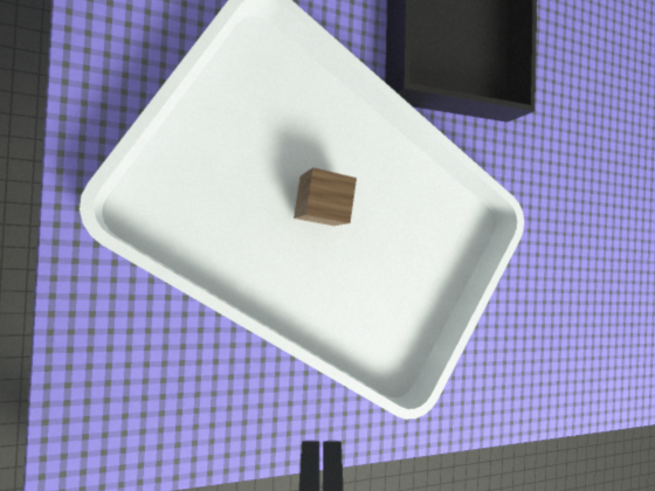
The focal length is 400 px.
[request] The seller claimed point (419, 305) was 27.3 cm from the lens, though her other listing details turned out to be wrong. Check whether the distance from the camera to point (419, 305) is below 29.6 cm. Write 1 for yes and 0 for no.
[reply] 0
